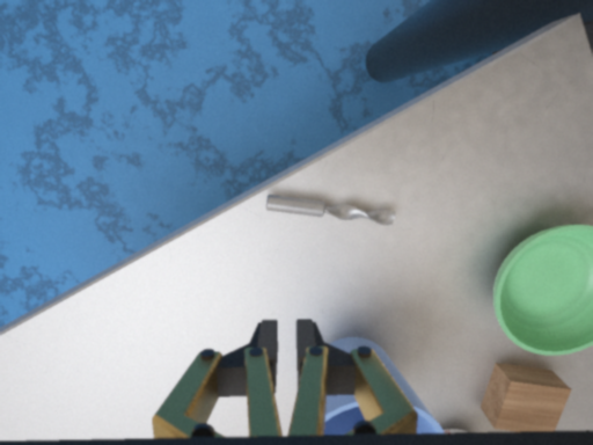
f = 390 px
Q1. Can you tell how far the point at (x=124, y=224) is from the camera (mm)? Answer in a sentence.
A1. Seen from the camera, the point at (x=124, y=224) lies at a depth of 963 mm.

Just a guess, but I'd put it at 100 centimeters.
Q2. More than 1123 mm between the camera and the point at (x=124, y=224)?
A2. Nope.

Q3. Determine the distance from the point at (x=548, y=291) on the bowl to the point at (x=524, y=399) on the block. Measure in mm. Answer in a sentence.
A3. The 3D distance between the point at (x=548, y=291) on the bowl and the point at (x=524, y=399) on the block comes to 79 mm.

